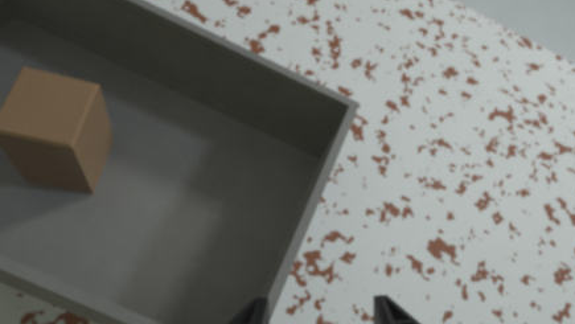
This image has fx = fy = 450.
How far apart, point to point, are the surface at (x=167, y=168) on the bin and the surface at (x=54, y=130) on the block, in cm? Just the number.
6.7
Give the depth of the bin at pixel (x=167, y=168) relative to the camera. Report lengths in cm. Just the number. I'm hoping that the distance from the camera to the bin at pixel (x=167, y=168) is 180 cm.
25.7
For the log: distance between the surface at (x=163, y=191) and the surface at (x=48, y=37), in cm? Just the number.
12
